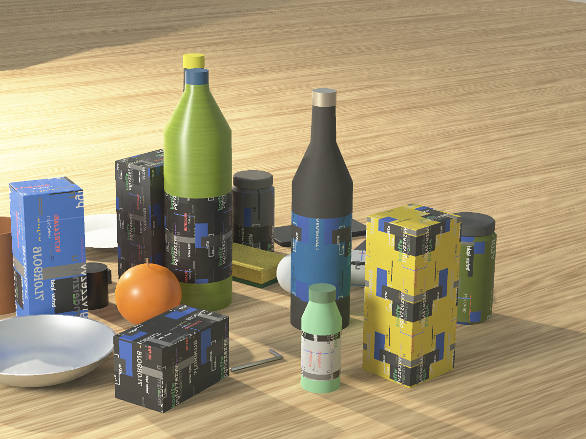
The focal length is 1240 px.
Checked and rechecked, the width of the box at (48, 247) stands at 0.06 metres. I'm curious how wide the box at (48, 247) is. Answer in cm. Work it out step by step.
True span ≈ 6.0 cm (your figure)
There's nothing to calculate: the width is 6.0 cm.
